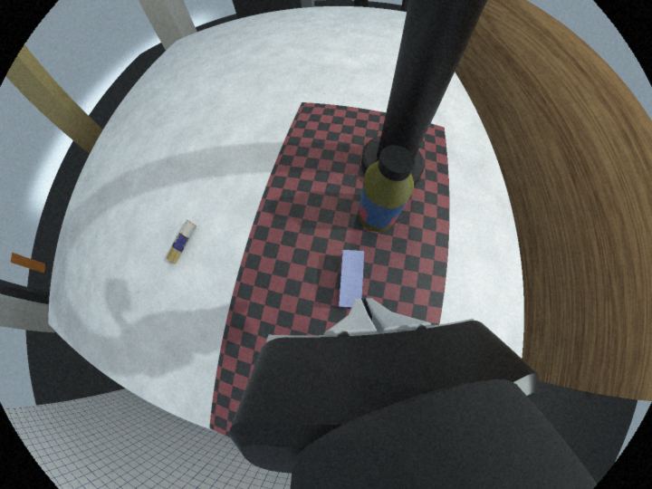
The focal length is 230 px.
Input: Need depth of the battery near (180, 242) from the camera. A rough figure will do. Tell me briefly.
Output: Roughly 11 inches.
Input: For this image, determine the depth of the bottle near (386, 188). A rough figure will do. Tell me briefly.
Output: Roughly 8 inches.
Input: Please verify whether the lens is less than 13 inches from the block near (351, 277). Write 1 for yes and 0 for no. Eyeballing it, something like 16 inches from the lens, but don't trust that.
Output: 1
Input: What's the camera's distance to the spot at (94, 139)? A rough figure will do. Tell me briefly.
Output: Estimated at 28 inches.
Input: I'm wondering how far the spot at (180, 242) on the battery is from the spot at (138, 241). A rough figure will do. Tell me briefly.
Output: Roughly 5 inches.
